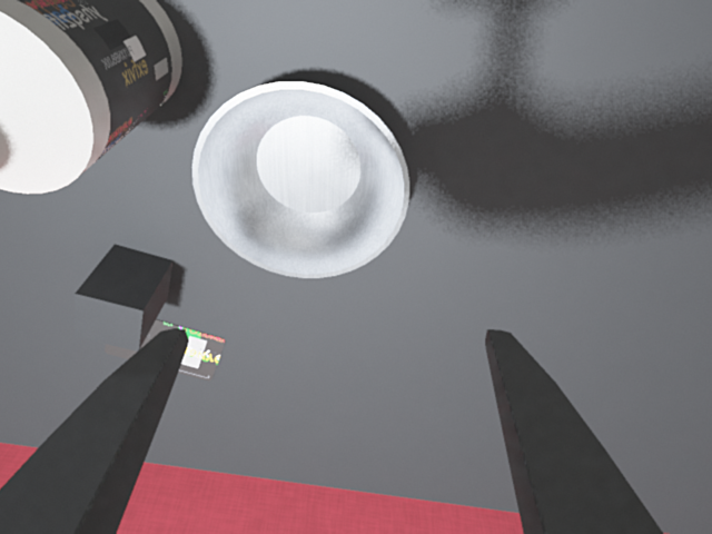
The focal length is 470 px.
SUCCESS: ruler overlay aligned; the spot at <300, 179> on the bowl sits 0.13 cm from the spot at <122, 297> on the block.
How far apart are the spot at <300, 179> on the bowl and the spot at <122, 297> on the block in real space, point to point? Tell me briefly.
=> 0.13 cm can't be right. It looks like about 0.13 m.
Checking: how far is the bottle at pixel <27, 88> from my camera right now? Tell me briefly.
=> Close to 0.16 m.
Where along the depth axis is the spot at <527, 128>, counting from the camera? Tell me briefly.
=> I'd estimate 0.27 m.
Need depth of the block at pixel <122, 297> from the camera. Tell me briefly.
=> I'd say 0.29 m.
